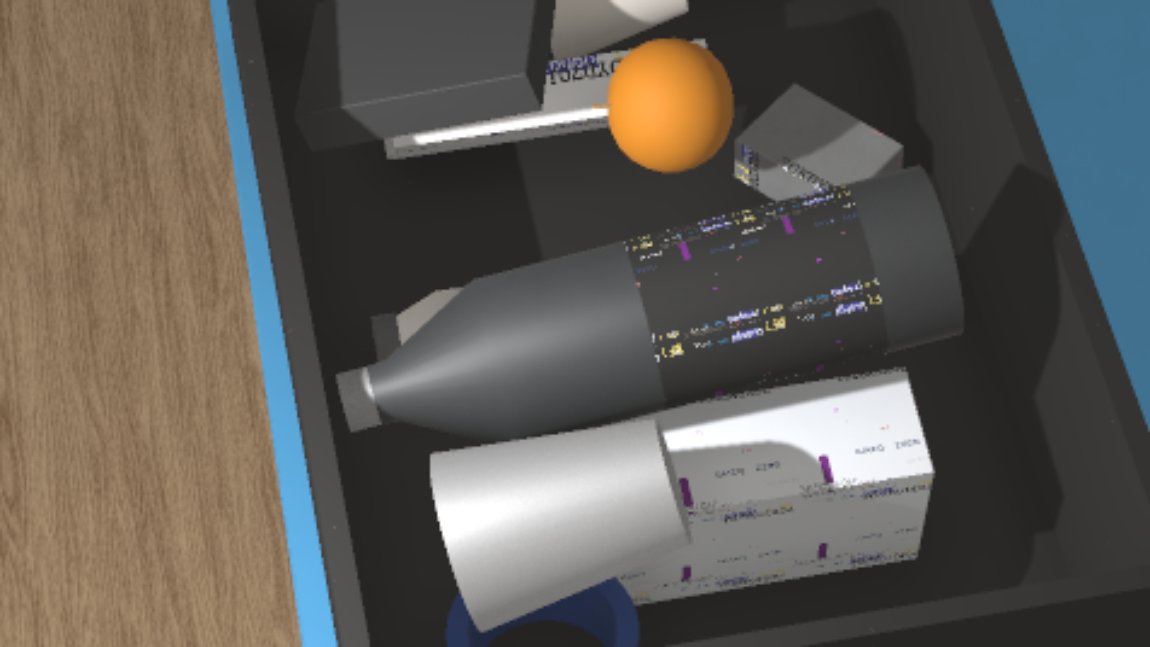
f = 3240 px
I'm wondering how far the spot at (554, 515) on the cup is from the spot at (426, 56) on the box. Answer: roughly 0.33 meters
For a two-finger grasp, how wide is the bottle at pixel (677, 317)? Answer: My estimate is 0.09 meters.
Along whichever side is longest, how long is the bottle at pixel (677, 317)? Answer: It's 0.31 meters long.
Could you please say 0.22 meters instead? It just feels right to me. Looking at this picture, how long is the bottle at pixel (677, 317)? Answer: 0.31 meters or so.
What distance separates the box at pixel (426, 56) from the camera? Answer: The box at pixel (426, 56) sits about 1.76 meters away.
